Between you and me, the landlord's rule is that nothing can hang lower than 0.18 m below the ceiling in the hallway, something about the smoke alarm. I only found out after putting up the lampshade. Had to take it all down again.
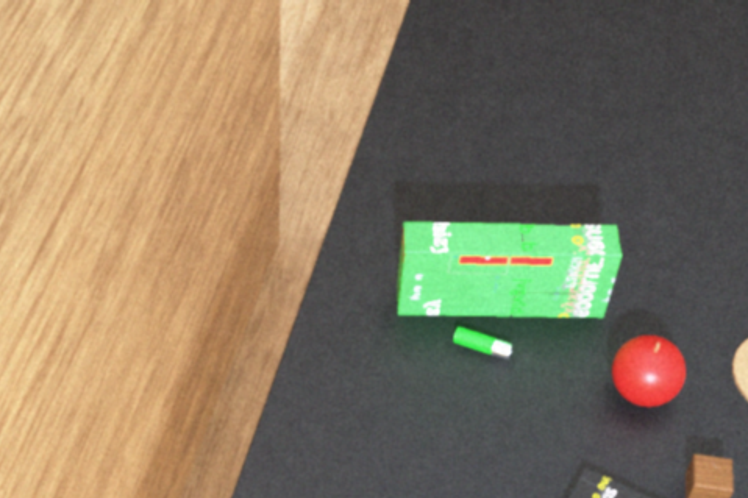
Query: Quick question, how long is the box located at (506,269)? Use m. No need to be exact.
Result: 0.19
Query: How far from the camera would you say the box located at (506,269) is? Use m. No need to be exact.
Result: 1.24
